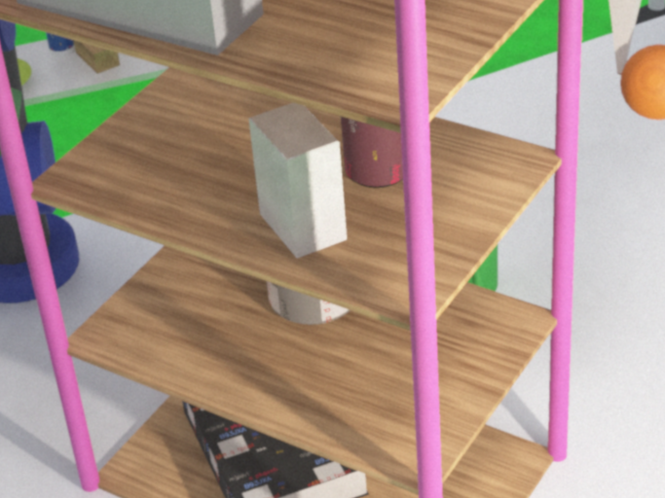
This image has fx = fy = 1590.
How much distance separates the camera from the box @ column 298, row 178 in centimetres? 113.3 centimeters
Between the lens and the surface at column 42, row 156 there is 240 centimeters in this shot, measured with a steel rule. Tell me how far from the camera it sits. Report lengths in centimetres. 240 centimeters
